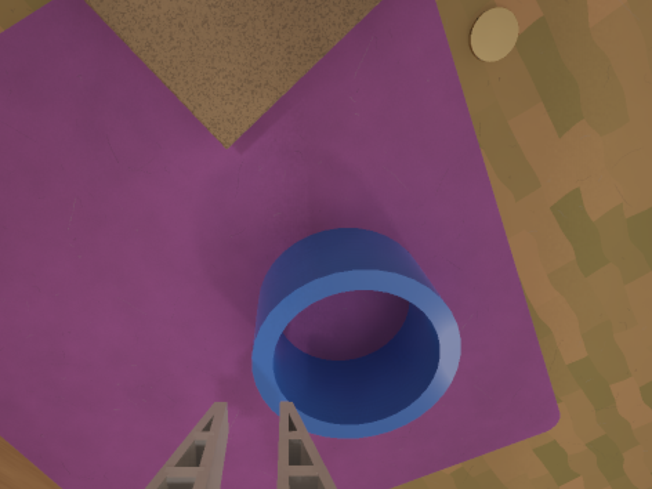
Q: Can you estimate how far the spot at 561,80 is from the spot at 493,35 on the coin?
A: roughly 41mm
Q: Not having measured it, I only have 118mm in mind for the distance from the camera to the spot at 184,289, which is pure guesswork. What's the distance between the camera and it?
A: roughly 210mm
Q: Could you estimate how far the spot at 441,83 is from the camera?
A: roughly 182mm
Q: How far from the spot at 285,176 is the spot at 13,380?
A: roughly 202mm
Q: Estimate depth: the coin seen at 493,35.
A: roughly 177mm
